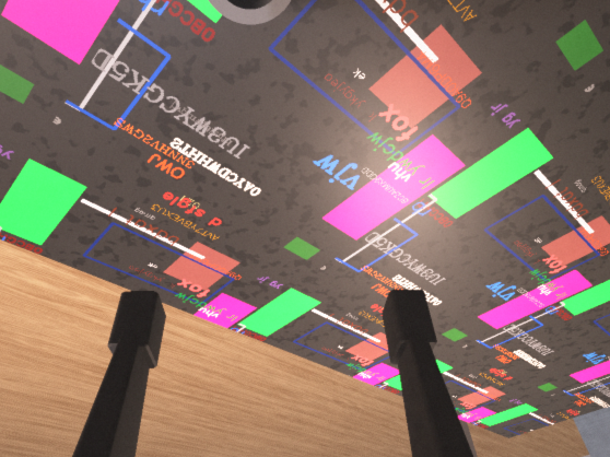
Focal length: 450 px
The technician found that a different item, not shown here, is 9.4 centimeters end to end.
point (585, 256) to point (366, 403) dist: 247.9 centimeters
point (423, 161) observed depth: 33.2 centimeters
